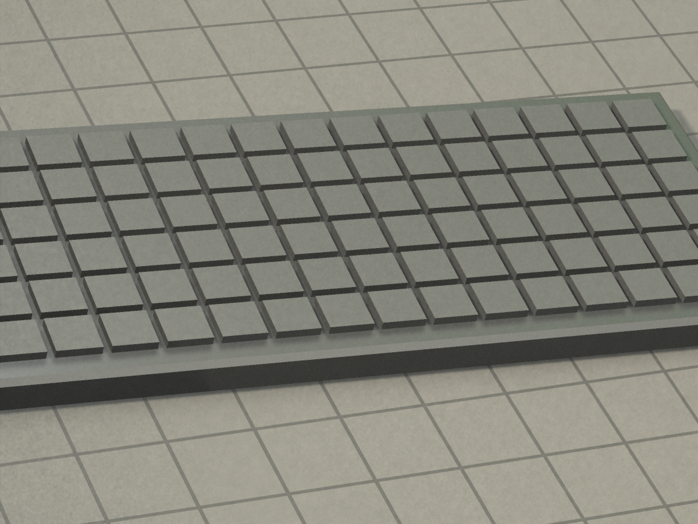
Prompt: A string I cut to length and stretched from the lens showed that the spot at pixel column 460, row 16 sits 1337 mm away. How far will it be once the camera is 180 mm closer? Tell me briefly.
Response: That would be 1157 mm.

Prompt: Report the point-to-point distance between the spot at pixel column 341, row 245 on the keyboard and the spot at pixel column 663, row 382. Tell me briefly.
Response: 130 mm

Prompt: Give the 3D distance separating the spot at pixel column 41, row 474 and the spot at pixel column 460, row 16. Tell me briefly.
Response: I get 351 mm.

